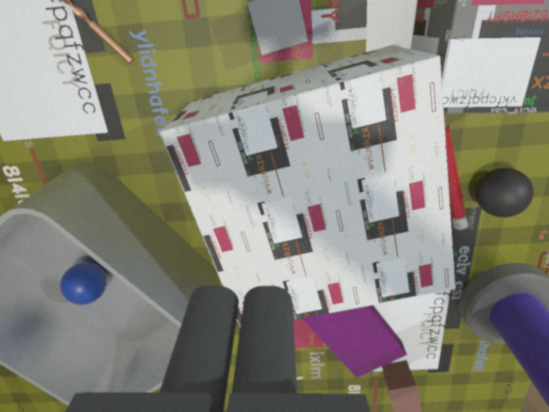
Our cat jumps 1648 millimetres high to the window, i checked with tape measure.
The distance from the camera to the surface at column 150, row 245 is 311 millimetres.
